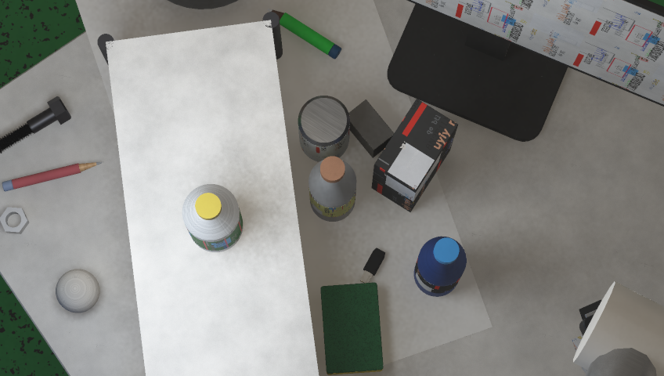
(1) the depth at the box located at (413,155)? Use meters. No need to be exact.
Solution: 2.4 m
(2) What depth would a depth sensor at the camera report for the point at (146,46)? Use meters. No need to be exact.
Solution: 2.4 m
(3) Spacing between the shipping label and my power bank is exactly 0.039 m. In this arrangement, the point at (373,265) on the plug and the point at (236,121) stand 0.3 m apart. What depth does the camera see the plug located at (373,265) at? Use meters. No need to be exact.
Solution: 2.7 m
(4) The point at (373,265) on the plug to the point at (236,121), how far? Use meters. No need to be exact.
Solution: 0.3 m
